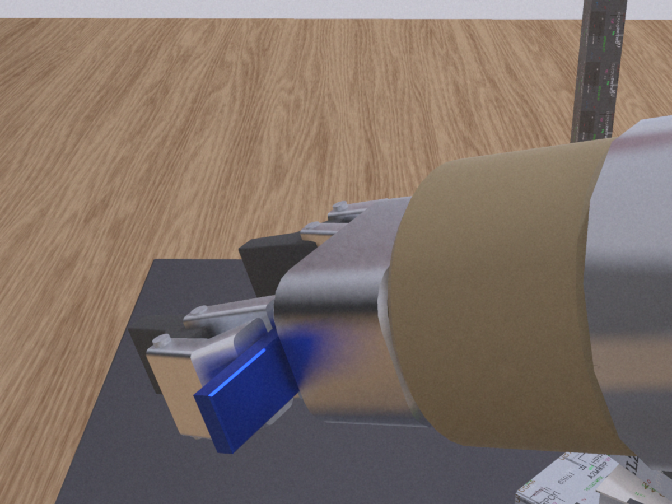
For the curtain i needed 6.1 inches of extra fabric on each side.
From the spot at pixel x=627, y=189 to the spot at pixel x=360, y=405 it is 3.3 inches.
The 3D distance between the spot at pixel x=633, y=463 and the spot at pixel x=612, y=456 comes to 0.5 inches.
